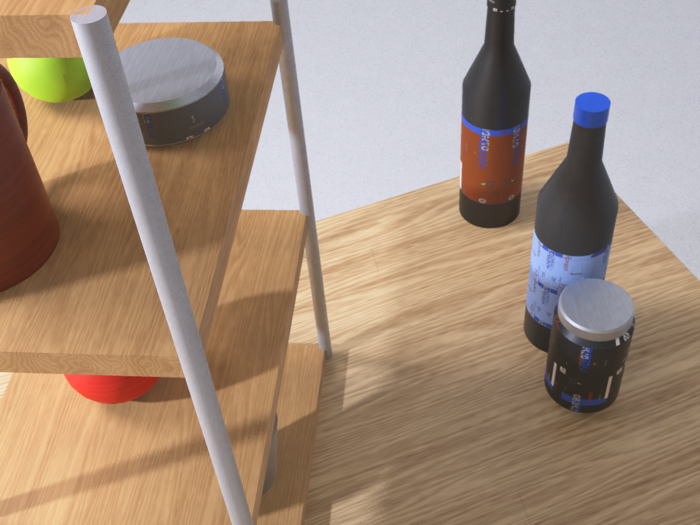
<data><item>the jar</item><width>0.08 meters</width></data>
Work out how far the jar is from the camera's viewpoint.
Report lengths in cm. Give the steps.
Real size = 8.0 cm (your figure)
Edge pixels: (550, 336), (627, 354)
Size in the image = √((627 - 550)² + (354 - 336)²) = 79 px
Focal length ≈ 900 px
Depth = focal length × real size / size in the image = 900 × 8.0 / 79 = 91.1 cm
